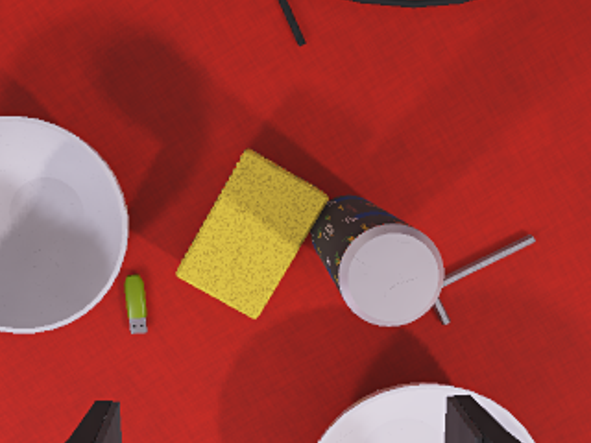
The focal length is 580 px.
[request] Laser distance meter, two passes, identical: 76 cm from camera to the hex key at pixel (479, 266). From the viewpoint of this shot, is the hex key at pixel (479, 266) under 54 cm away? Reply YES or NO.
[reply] NO
